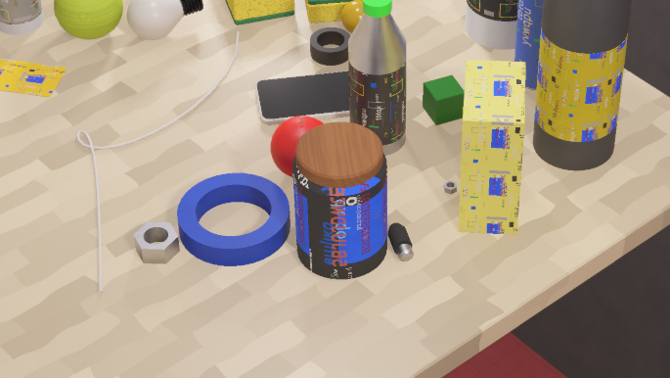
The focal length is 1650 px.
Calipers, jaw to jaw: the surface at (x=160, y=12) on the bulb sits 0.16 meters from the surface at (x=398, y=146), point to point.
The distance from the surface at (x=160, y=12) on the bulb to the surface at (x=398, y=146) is 0.16 meters.
